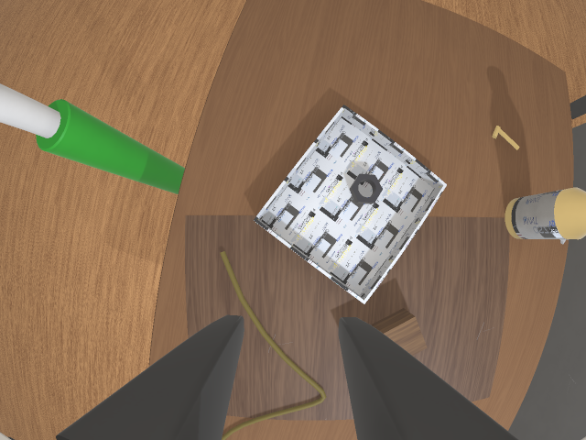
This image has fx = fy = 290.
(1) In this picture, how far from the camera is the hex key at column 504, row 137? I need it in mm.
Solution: 336 mm
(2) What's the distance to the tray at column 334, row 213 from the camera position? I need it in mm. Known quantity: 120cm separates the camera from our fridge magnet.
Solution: 341 mm
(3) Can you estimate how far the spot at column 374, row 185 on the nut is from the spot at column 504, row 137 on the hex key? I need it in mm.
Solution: 225 mm
